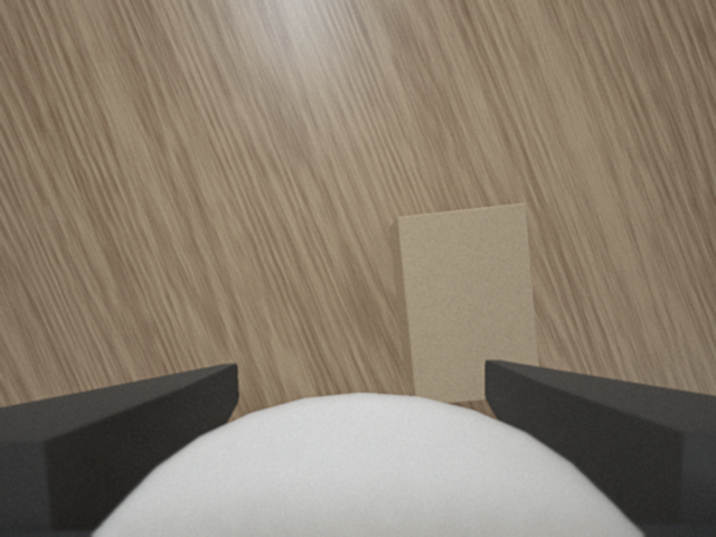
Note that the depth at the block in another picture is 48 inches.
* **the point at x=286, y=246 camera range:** 10.2 inches
